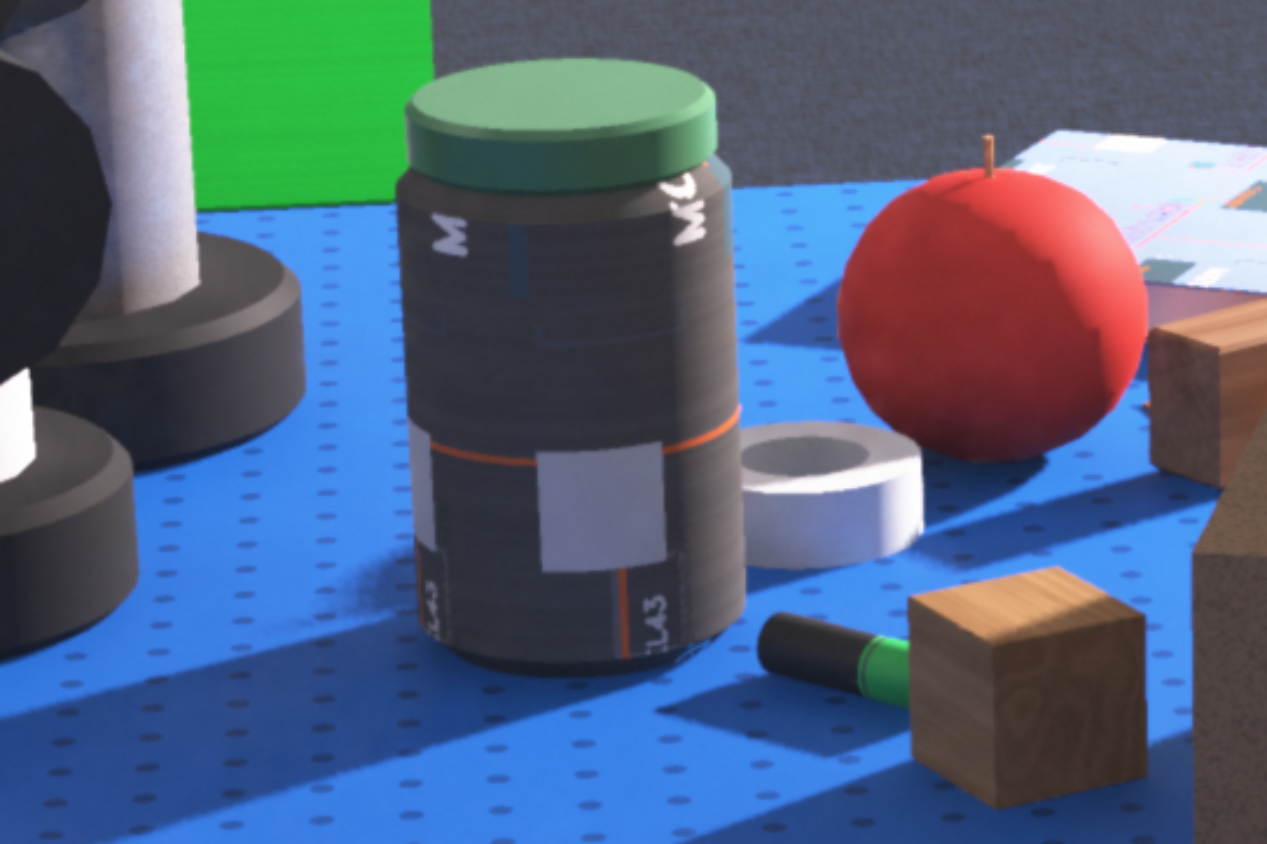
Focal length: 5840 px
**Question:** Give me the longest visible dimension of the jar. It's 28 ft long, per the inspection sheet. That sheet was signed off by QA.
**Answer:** 28 ft can't be right. It looks like about 0.5 ft.

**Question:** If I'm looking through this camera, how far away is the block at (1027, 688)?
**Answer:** 4 ft

